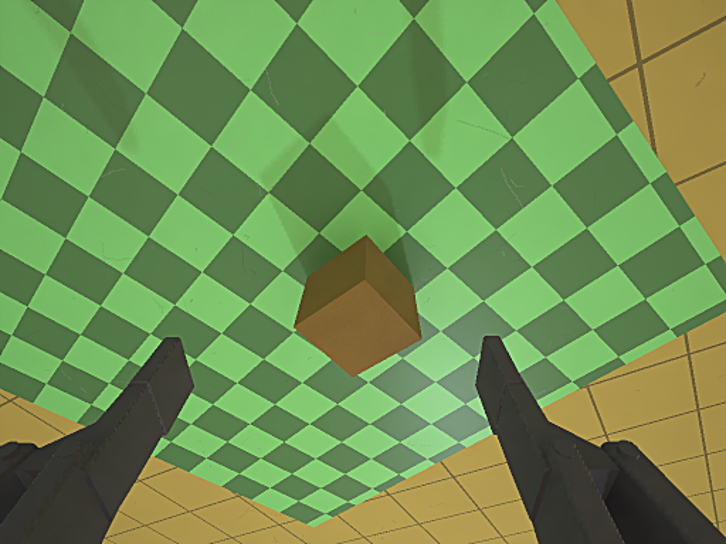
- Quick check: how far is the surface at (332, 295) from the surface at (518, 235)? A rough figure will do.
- 9 centimeters
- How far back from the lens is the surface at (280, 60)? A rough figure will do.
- 13 centimeters
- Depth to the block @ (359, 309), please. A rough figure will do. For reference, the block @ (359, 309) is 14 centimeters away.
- 14 centimeters
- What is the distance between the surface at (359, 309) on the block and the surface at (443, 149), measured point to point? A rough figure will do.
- 7 centimeters
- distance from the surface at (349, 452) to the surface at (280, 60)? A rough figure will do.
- 23 centimeters
